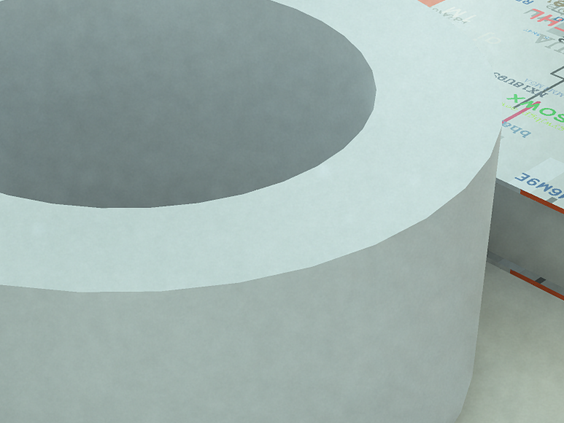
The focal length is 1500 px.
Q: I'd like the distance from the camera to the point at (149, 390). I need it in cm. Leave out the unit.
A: 19.5
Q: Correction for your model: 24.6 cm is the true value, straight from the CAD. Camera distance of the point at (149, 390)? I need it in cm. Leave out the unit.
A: 24.6
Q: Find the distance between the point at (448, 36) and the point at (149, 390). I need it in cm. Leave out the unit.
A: 11.3
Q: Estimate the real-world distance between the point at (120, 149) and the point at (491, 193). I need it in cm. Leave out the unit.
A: 10.7
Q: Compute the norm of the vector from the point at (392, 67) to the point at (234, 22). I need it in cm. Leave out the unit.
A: 4.9
